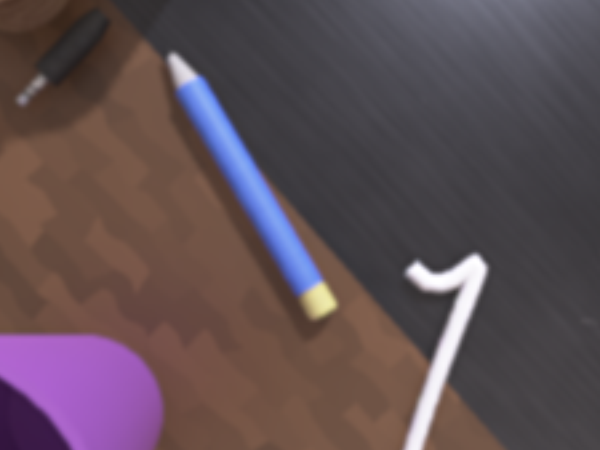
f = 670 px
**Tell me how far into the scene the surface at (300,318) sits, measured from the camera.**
The camera sees the surface at (300,318) at a depth of 261 mm.

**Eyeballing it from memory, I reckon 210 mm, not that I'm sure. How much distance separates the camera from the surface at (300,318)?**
Measured from the camera, the surface at (300,318) is 261 mm away.

